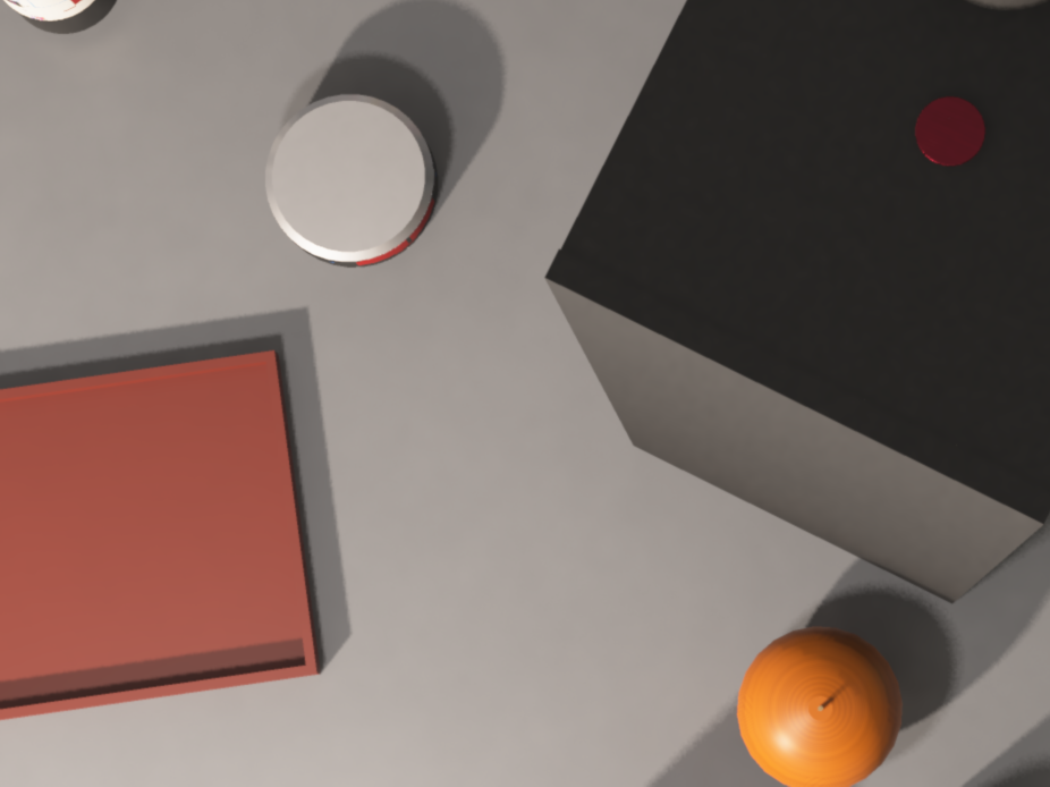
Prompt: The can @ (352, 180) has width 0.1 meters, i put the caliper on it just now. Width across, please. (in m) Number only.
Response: 0.1

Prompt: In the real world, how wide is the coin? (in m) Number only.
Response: 0.03

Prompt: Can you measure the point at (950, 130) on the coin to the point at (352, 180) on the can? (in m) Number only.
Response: 0.9

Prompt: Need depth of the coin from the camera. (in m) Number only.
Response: 1.55

